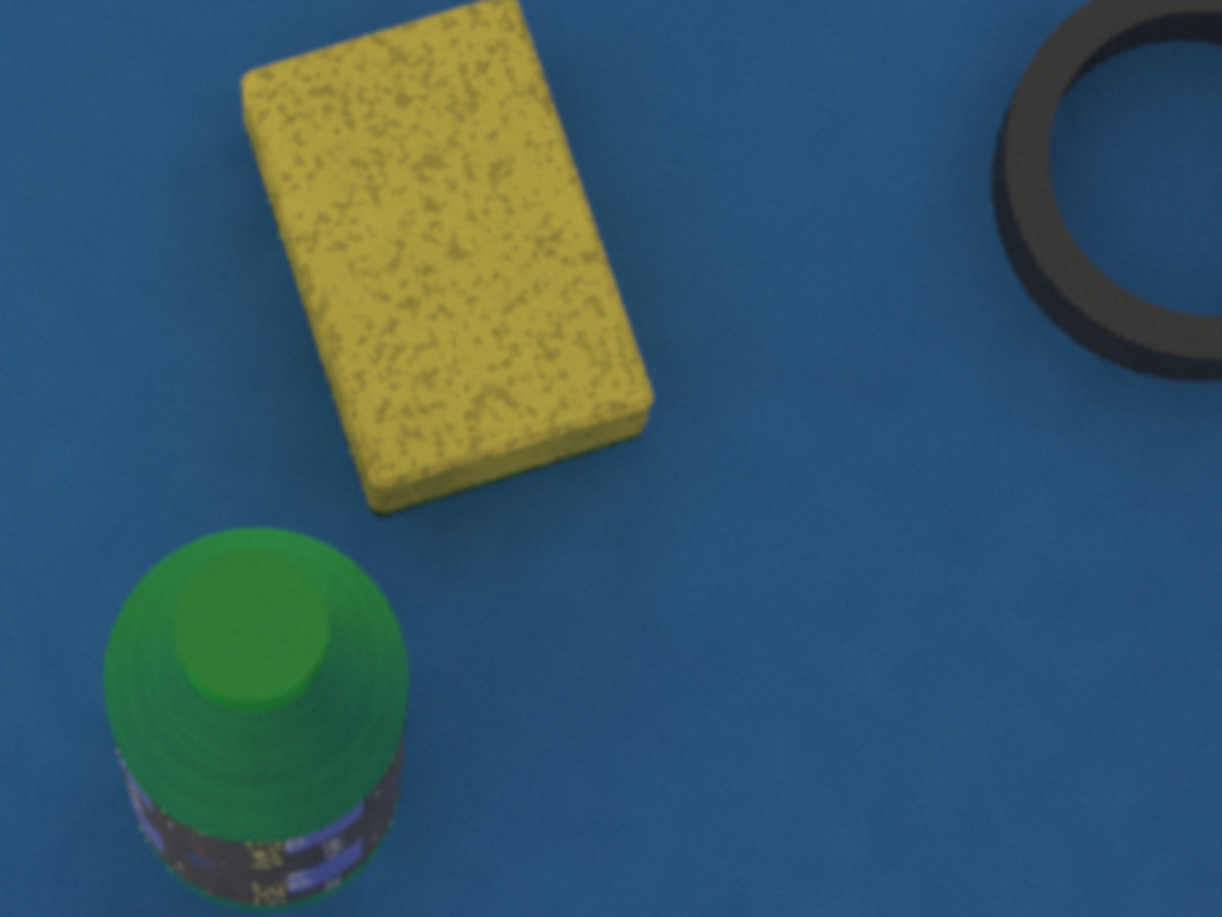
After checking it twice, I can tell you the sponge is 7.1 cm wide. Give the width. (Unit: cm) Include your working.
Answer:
Physical span = 7.1 cm (as stated)
There's nothing to calculate: the width is 7.1 cm.
